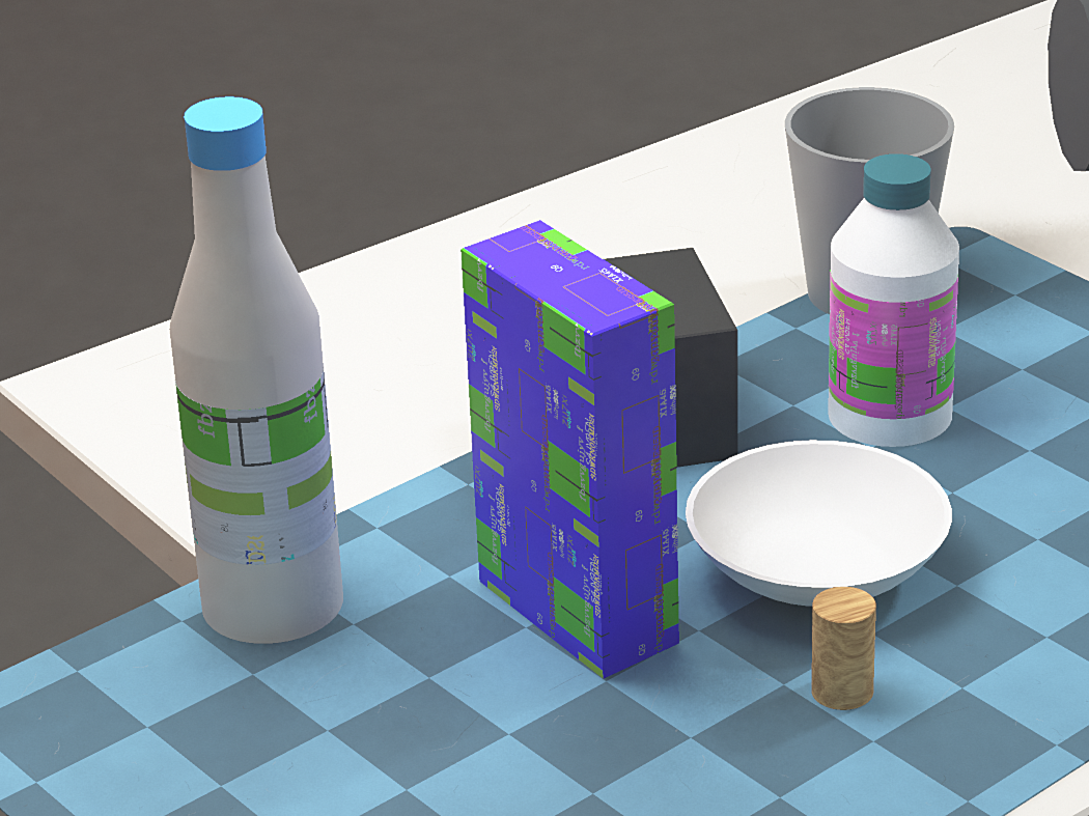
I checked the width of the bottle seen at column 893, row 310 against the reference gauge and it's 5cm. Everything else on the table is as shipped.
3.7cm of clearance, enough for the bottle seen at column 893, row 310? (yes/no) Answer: No
